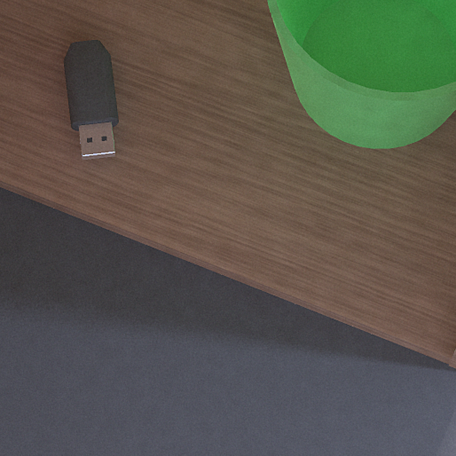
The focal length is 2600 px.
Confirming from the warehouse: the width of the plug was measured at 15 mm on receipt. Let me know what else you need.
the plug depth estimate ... 832 mm.
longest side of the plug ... 39 mm.
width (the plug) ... 15 mm.
